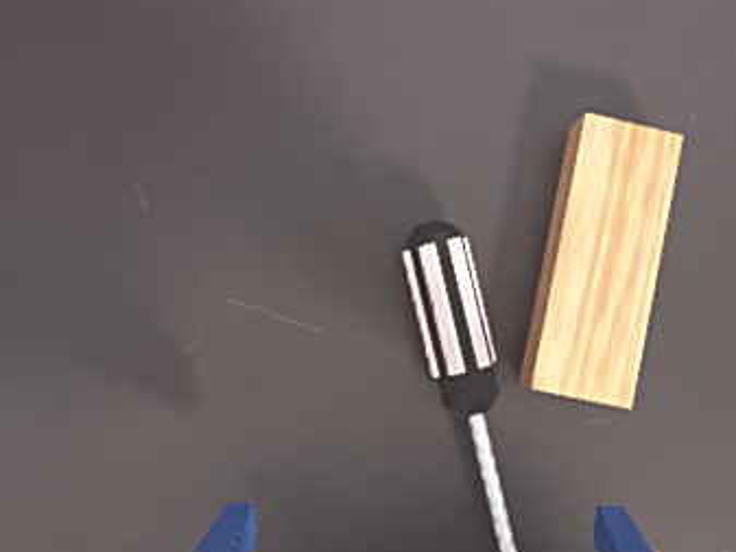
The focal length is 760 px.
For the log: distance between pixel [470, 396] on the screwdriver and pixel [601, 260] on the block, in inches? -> 1.6 inches
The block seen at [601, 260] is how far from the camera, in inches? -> 6.4 inches
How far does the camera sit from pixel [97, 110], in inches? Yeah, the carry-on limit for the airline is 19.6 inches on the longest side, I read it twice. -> 7 inches
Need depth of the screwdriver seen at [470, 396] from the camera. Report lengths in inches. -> 6.3 inches
